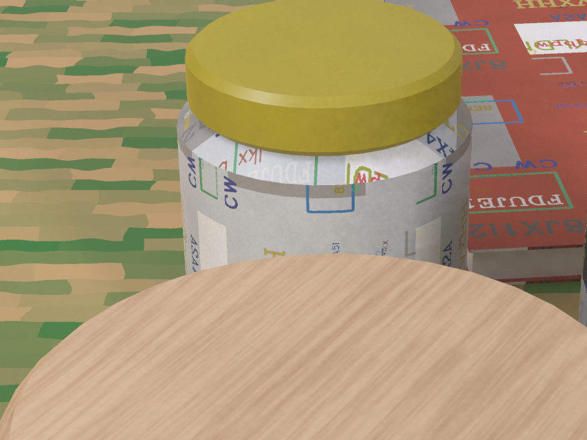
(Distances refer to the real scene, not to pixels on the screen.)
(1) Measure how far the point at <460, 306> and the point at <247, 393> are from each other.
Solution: ~1.3 inches.
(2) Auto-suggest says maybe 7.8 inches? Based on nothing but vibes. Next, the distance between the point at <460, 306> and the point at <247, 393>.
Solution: ~1.3 inches.
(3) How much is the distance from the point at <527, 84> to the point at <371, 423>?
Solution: ~16.2 inches.
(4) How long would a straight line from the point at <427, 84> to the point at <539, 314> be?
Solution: ~6.8 inches.
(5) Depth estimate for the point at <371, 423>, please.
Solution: ~7.1 inches.
